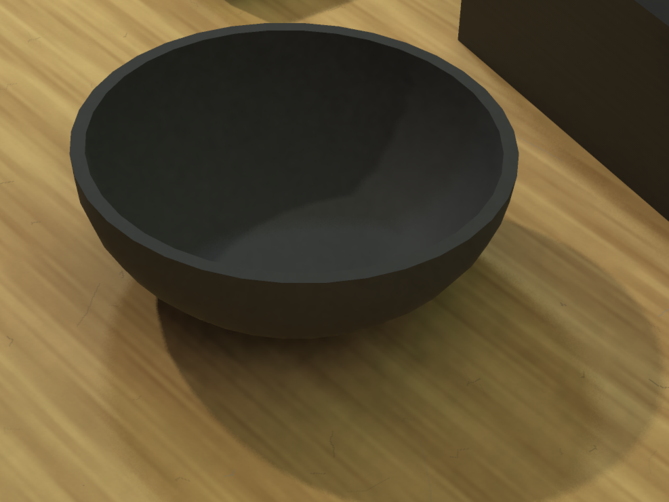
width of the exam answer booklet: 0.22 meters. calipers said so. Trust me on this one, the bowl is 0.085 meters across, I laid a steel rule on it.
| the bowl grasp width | 0.085 meters |
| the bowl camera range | 0.471 meters |
